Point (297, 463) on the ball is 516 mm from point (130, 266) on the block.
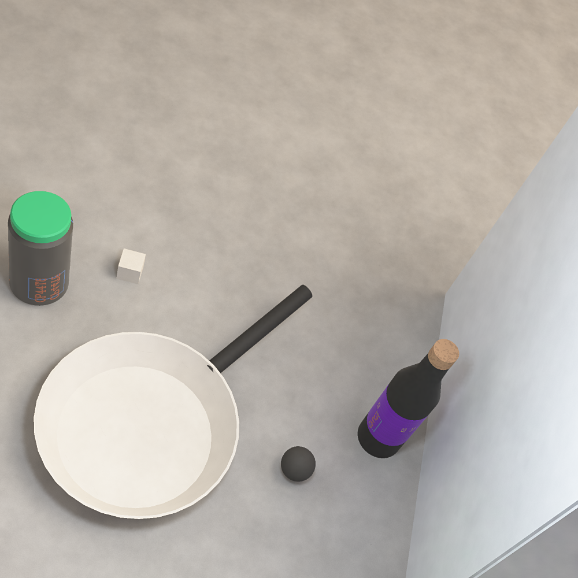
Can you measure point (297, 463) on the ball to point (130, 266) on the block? I get 516 mm.
